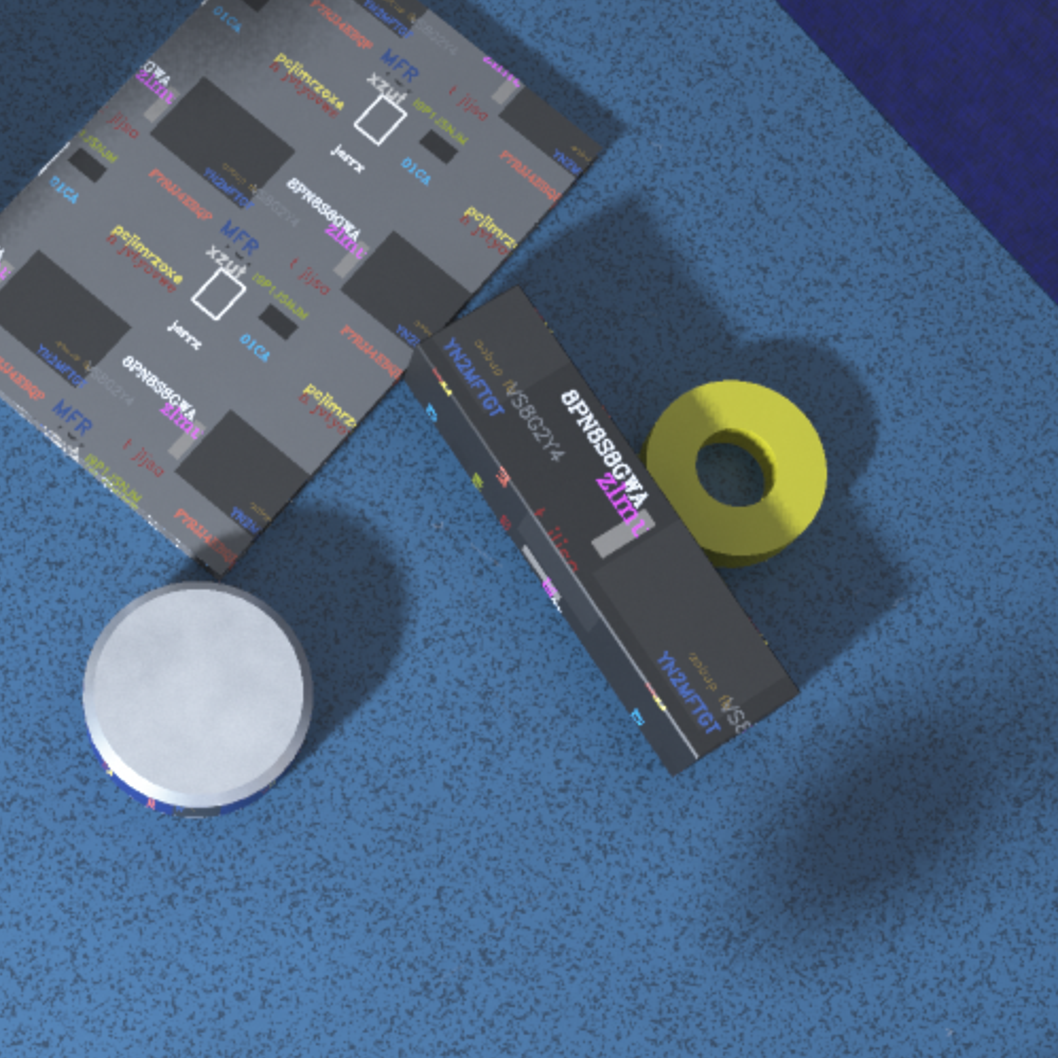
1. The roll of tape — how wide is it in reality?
63 millimetres.
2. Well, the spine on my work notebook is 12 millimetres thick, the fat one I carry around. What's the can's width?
84 millimetres.
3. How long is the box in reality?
187 millimetres.
